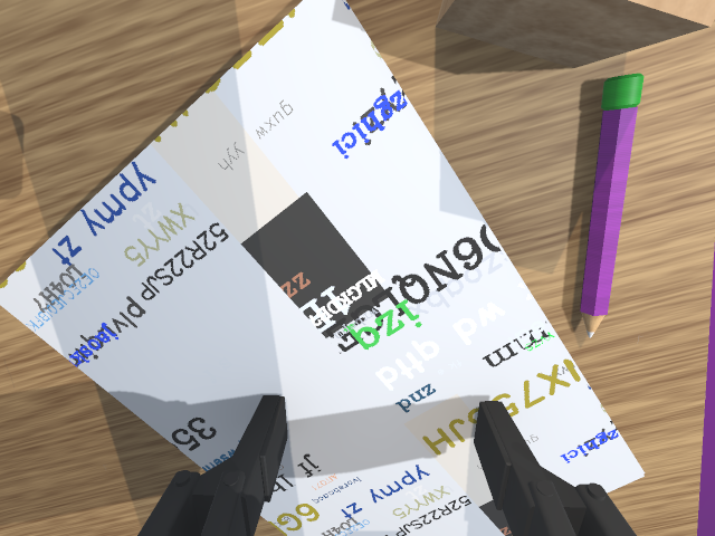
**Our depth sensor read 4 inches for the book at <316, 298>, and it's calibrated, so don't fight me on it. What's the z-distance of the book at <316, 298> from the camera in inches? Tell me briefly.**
4 inches.

